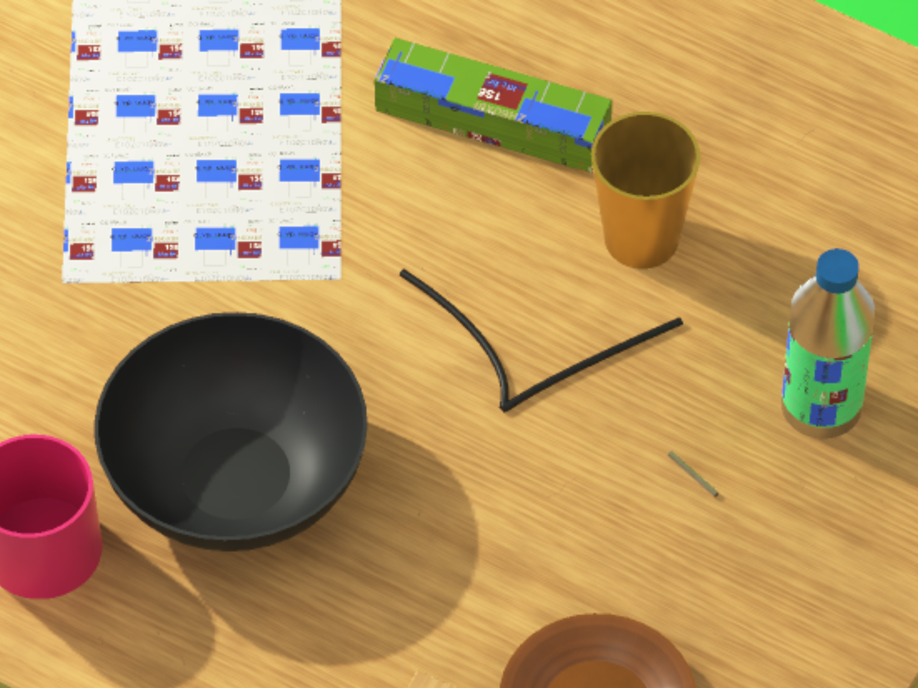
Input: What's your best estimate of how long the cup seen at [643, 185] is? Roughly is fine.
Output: 0.1 meters.
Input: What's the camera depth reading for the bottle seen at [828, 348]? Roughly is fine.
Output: 3.1 meters.
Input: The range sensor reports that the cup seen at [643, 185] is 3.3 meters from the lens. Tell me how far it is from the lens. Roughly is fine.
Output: 3.3 meters.
